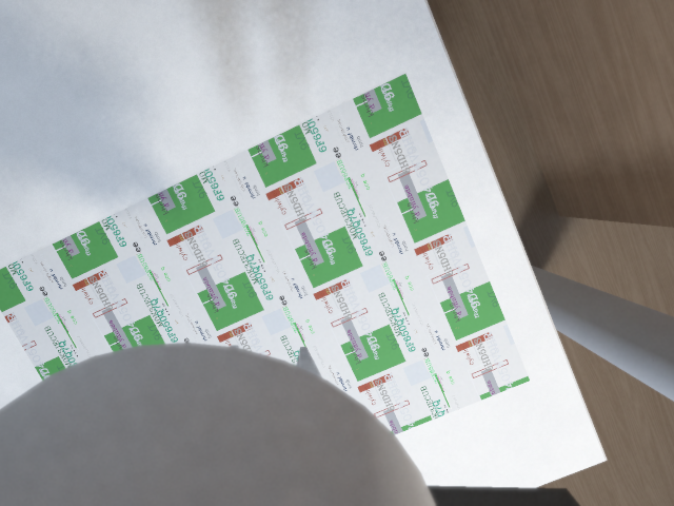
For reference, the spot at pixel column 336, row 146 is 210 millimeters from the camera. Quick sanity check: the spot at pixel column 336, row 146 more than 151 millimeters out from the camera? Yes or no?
yes
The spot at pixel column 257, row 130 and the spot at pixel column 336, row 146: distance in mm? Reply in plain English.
Between the spot at pixel column 257, row 130 and the spot at pixel column 336, row 146, the distance is 44 millimeters.
